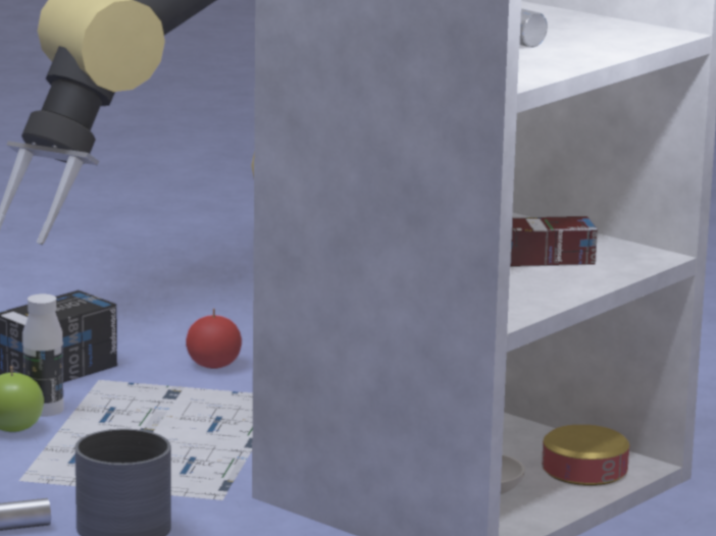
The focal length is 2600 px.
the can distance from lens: 8.3 ft
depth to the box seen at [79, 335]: 9.4 ft
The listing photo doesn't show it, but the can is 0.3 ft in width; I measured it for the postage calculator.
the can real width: 0.3 ft
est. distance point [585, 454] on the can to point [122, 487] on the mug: 1.7 ft
